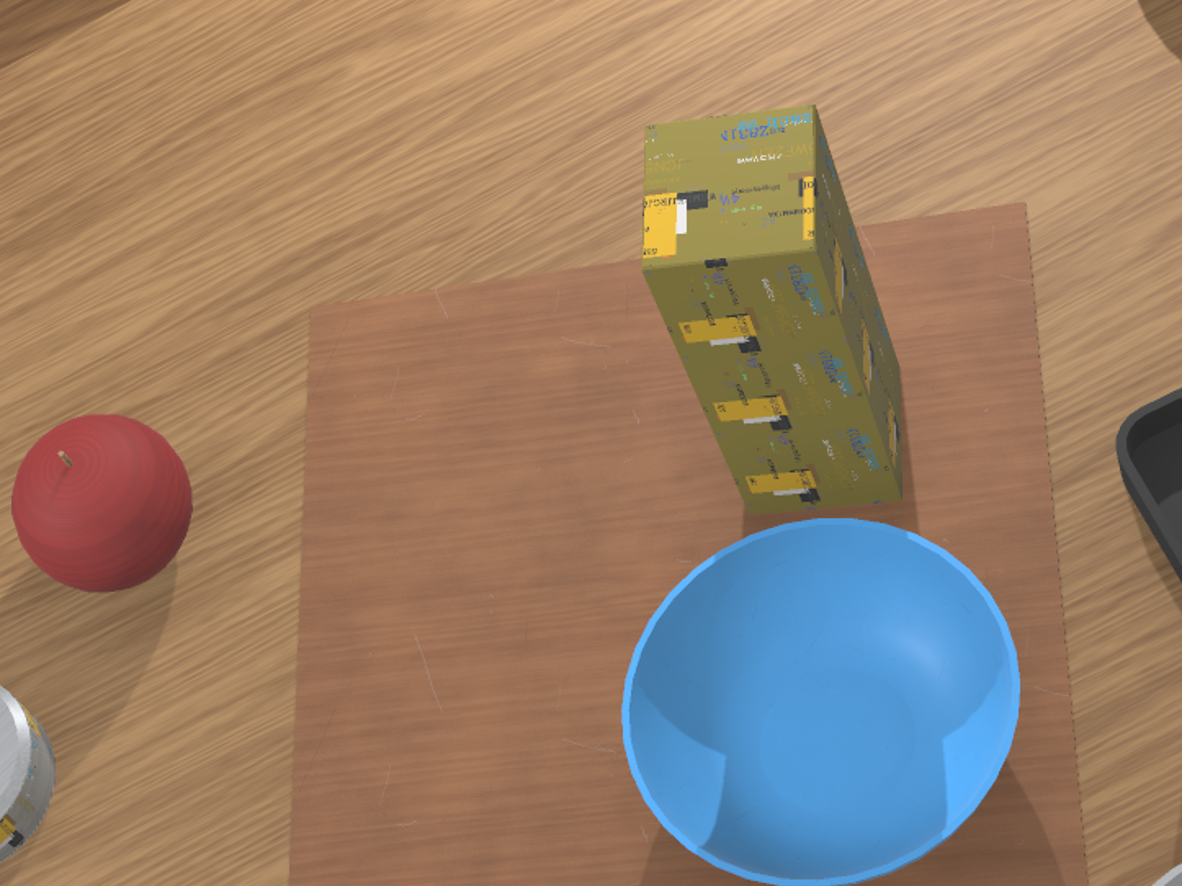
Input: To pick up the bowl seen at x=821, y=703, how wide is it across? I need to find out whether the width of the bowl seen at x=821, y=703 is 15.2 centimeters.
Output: Maybe 15.7 centimeters.
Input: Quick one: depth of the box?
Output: That's 114.6 centimeters.
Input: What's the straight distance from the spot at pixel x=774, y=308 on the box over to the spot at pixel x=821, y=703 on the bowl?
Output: 18.3 centimeters
